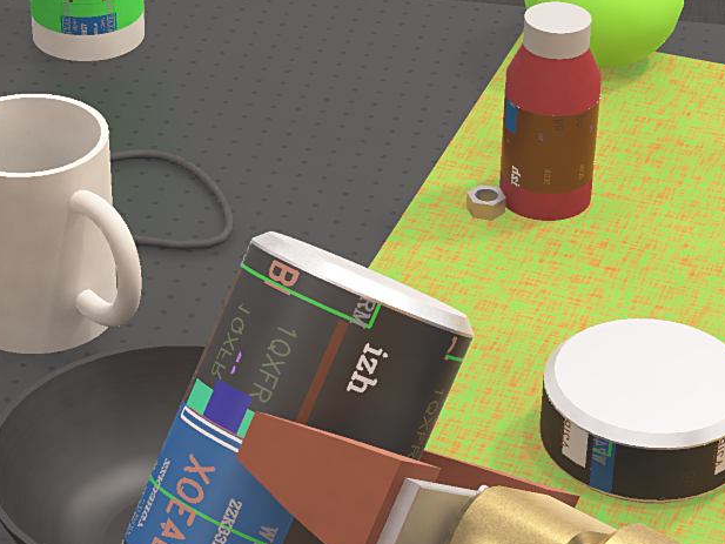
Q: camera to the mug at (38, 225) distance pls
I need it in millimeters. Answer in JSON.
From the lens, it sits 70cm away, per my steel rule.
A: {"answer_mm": 700}
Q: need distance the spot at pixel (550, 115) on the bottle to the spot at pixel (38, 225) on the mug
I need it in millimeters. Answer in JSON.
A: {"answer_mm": 176}
